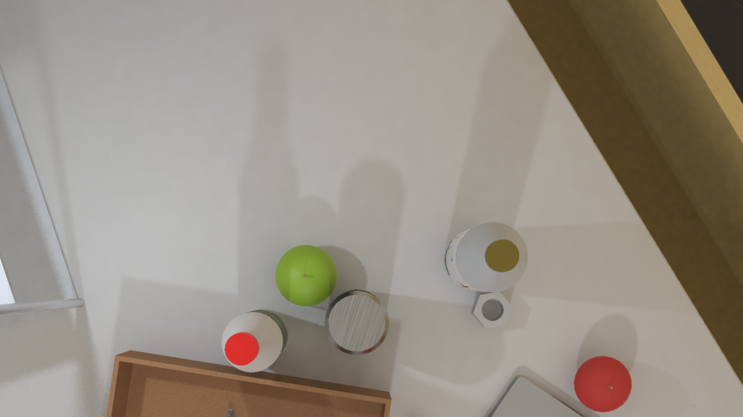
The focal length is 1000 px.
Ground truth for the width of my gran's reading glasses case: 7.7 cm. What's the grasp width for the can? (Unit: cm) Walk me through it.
Depth ≈ 102.0 cm
Edge pixels: (334, 345), (379, 300)
Apparent span = sqrt((379 - 334)^2 + (345 - 300)^2) = 64 px
Actual span = depth * apparent span / focal length = 102.0 * 64 / 1000 = 6.5 cm
